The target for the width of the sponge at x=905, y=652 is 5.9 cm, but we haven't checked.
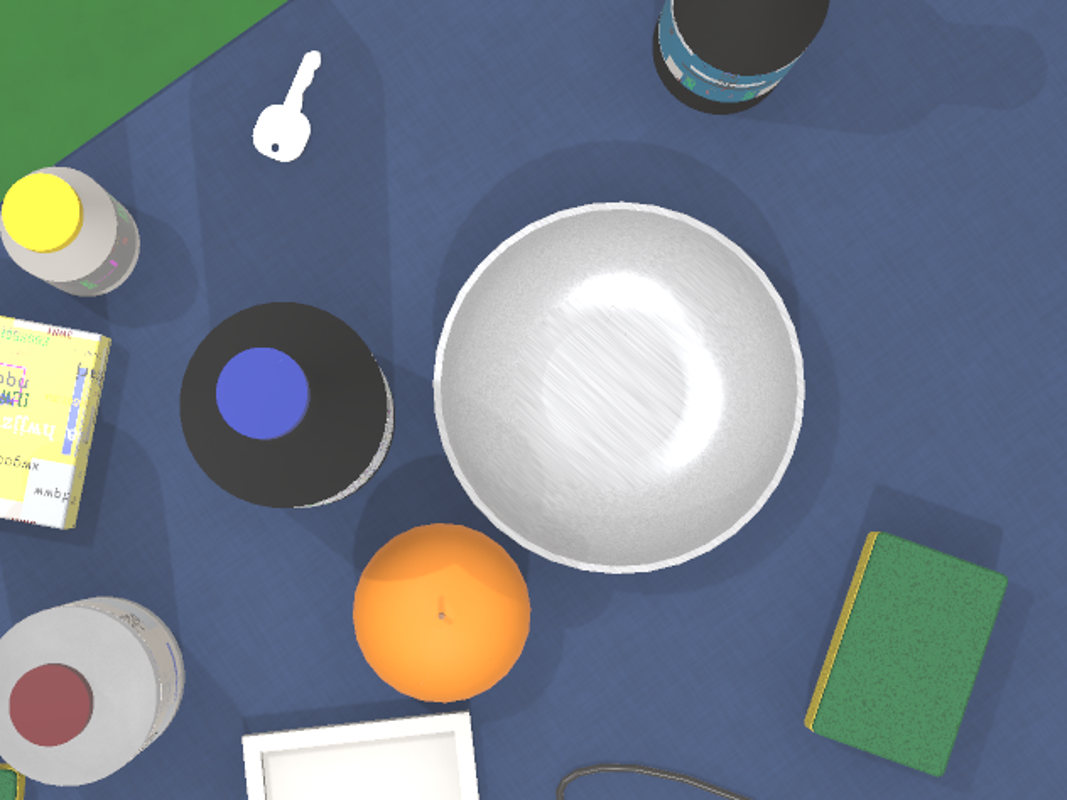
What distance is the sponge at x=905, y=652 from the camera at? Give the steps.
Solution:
Physical size: about 6.2 cm
Endpoints: (835, 628), (976, 676)
Size in pixels = sqrt((976 - 835)^2 + (676 - 628)^2) = 149 px
Focal length: about 2850 px
Distance = focal length * physical size / size in pixels = 2850 * 6.2 / 149 = 118.6 cm
